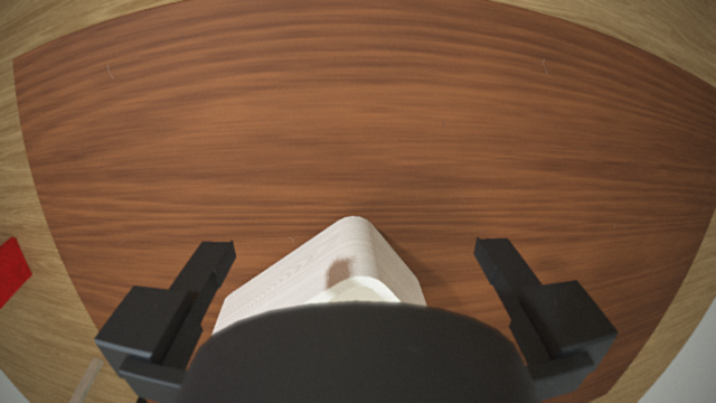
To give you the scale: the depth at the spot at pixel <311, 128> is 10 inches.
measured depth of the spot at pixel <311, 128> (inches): 10
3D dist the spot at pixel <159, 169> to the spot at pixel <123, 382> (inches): 108
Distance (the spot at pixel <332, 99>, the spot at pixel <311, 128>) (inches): 1
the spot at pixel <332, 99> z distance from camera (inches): 10
